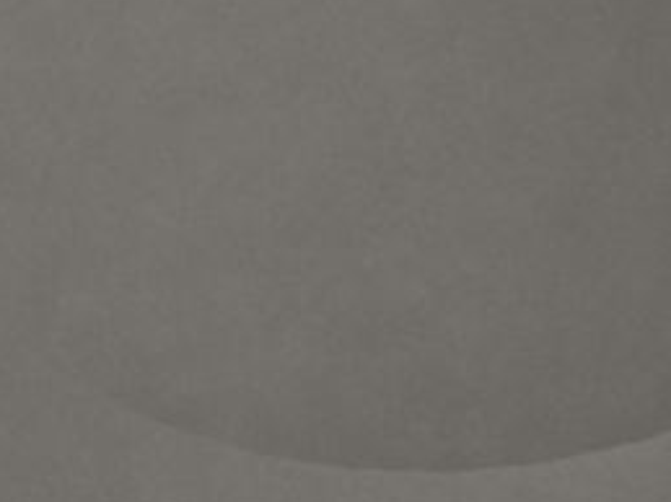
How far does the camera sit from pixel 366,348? 0.148 m.
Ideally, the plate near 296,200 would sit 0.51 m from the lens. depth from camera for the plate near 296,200 0.137 m.
